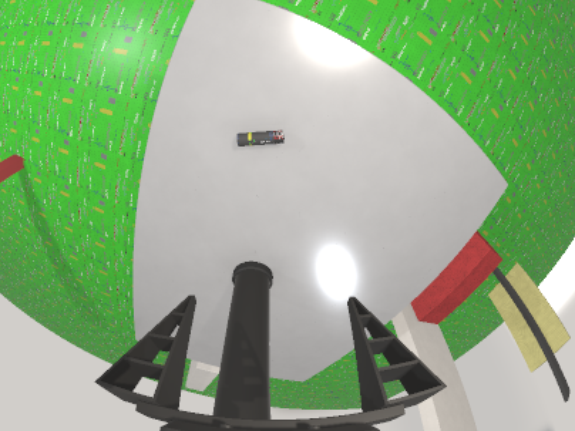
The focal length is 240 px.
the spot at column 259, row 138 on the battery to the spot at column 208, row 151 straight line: 9.2 cm
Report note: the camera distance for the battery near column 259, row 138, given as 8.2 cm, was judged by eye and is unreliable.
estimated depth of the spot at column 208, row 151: 36.7 cm
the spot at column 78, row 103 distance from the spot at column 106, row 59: 31.2 cm
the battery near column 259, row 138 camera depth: 34.2 cm
